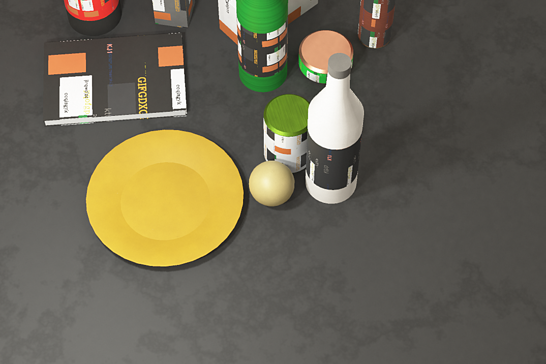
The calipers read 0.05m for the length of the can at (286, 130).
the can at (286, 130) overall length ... 0.05m.
